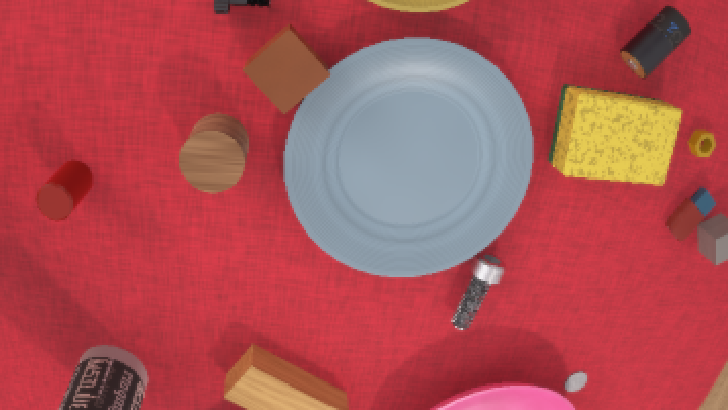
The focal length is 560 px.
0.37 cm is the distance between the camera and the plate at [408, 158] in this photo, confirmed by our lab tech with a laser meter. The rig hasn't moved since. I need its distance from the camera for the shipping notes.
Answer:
I think there's been a mix-up: it looks like 0.367 metres, not 0.37 cm.
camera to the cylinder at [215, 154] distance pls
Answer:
0.314 metres
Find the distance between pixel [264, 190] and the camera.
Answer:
0.368 metres
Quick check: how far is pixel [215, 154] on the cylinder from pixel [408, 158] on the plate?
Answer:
0.127 metres
